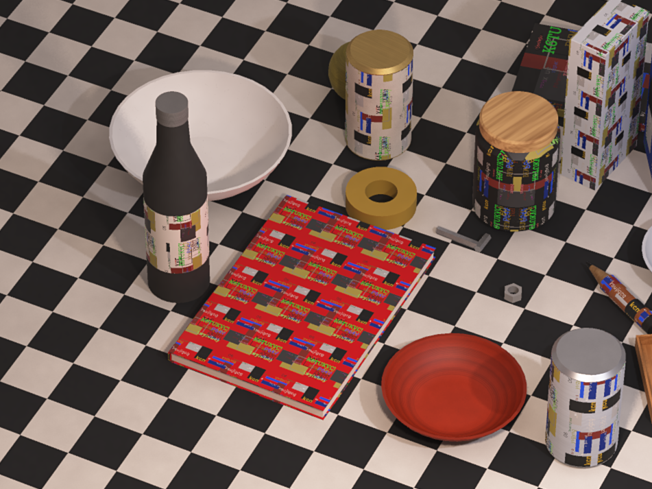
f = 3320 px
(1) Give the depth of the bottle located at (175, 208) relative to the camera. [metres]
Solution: 3.08 m
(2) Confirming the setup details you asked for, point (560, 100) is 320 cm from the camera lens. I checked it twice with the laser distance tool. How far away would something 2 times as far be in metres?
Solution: 6.4 m
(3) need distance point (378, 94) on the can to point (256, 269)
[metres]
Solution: 0.21 m
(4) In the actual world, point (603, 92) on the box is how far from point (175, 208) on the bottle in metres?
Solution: 0.41 m
